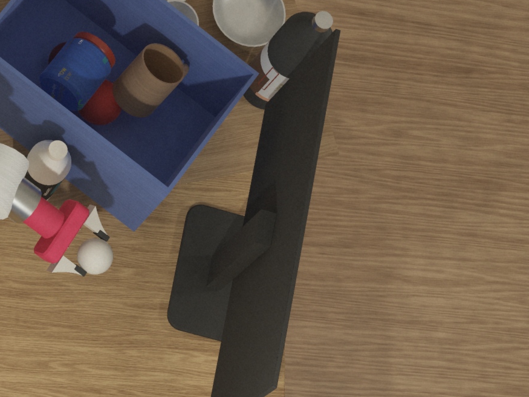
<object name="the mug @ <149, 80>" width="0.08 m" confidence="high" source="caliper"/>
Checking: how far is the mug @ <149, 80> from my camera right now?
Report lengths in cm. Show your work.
Actual size ≈ 8.0 cm (given)
Endpoints: (130, 64), (166, 97)
Size in pixels = sqrt((166 - 130)^2 + (97 - 64)^2) = 49 px
Focal length ≈ 2310 px
Depth = focal length * actual size / size in pixels = 2310 * 8.0 / 49 = 377.1 cm
